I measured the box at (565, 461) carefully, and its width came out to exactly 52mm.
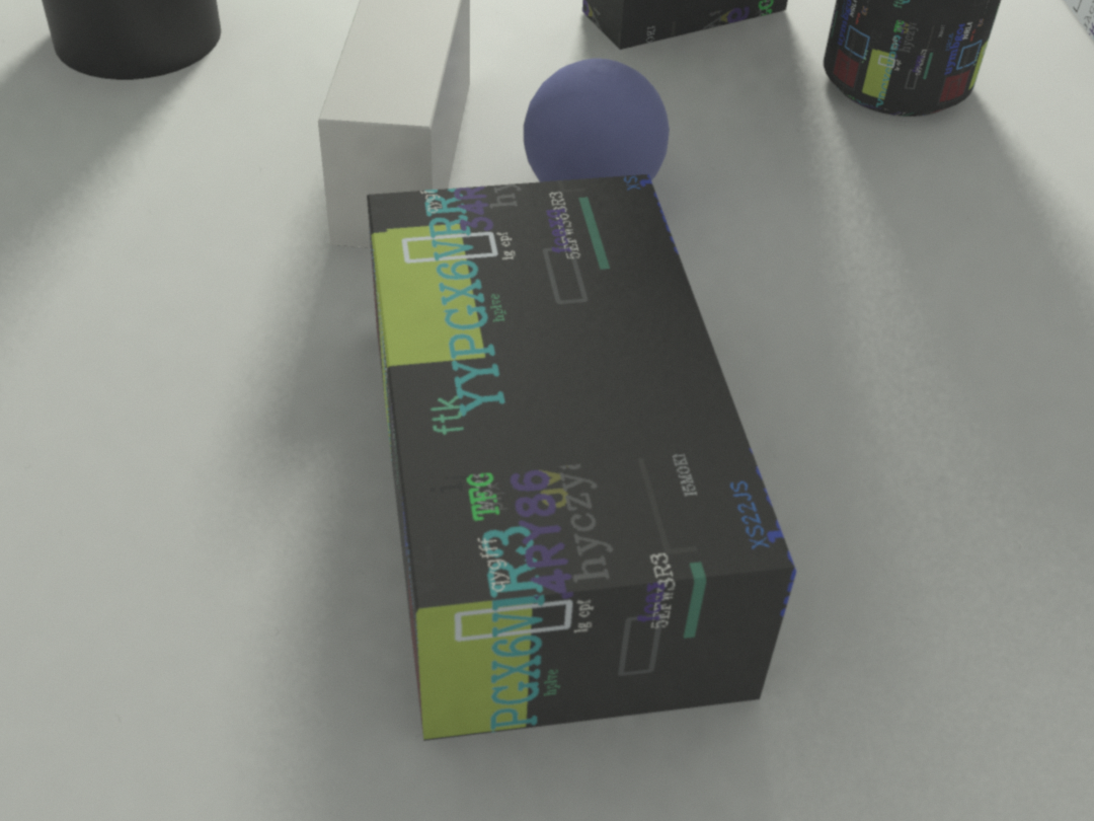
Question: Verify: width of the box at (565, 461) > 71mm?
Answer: nope

